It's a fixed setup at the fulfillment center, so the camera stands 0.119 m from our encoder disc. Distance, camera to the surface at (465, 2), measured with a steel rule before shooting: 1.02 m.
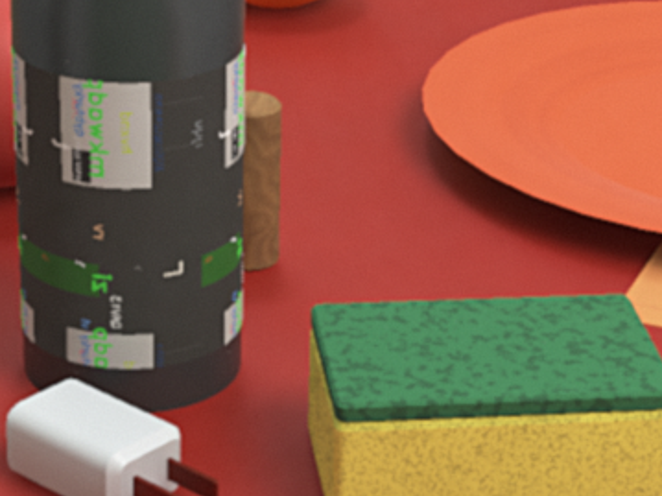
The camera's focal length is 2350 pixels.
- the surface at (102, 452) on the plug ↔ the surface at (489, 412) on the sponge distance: 0.103 m
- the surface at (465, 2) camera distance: 1.02 m
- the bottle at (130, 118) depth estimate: 0.645 m
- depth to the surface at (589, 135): 0.875 m
